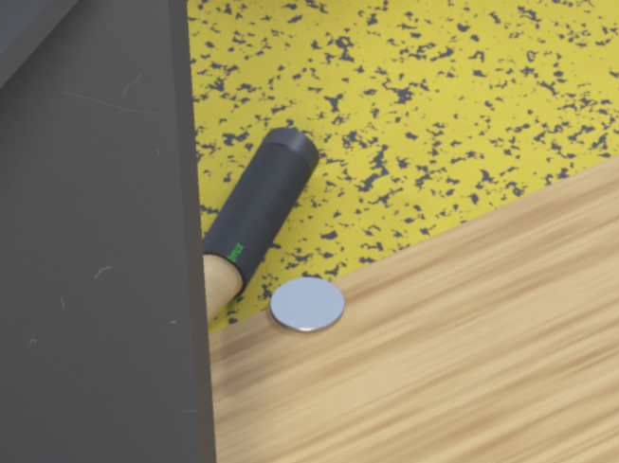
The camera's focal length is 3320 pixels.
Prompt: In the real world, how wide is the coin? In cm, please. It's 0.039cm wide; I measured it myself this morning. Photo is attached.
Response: It looks closer to 2.1cm, so I'd double-check that 0.039cm.

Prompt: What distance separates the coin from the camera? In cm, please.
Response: 96.3cm

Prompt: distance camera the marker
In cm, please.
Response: 96.8cm

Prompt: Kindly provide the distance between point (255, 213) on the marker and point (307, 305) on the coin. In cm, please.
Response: 3.1cm

